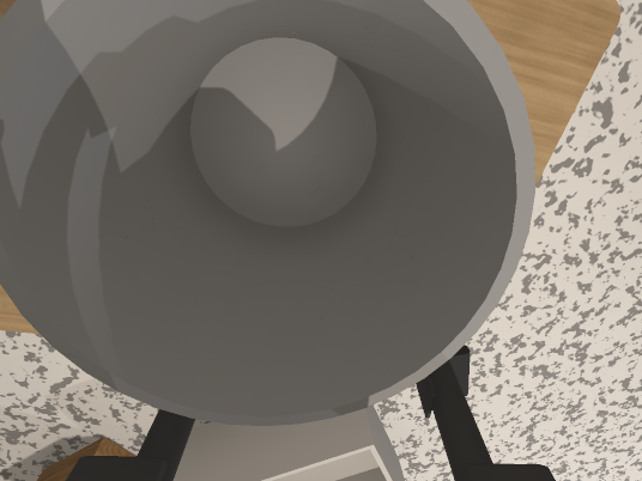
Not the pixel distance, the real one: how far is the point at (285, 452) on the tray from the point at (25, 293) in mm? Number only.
175
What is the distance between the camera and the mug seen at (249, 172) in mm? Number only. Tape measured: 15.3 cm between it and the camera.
153
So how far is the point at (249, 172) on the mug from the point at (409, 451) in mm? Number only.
264
